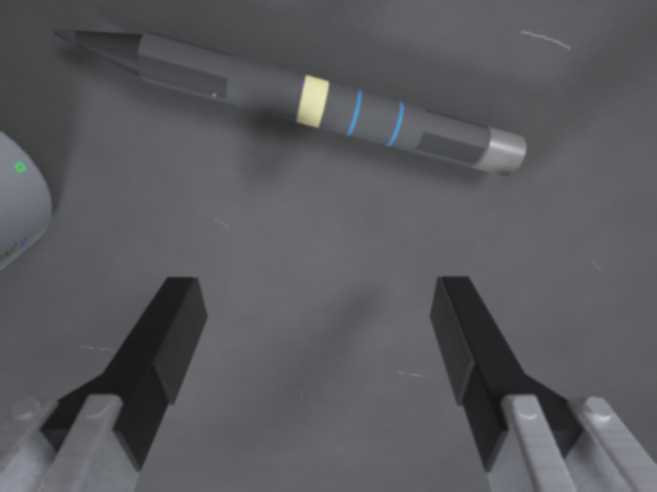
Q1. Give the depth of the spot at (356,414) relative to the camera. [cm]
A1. 21.1

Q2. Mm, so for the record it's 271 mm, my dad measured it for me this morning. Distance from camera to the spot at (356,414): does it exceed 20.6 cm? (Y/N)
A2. Y

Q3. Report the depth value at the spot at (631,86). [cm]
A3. 14.9

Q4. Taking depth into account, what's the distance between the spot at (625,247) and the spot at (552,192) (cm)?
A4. 5.8

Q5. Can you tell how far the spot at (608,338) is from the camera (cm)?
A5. 23

